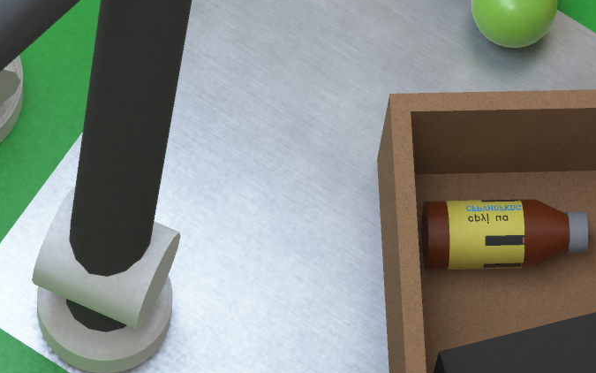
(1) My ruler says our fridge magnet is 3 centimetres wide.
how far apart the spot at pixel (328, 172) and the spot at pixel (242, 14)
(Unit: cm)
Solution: around 14 centimetres
